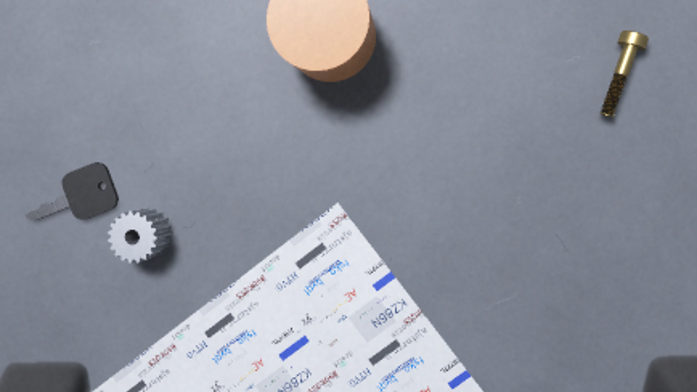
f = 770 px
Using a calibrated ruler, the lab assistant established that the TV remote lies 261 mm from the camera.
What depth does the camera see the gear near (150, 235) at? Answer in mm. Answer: 337
